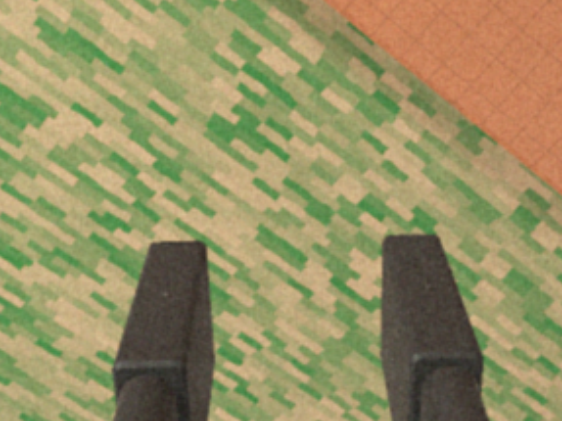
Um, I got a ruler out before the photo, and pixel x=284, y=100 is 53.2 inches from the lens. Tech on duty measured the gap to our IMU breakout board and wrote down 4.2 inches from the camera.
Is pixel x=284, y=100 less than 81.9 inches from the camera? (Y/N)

Y

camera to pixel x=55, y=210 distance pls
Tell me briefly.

56.4 inches.

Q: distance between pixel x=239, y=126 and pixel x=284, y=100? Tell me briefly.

It comes to 3.2 inches.

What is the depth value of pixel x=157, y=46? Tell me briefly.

That's 51.9 inches.

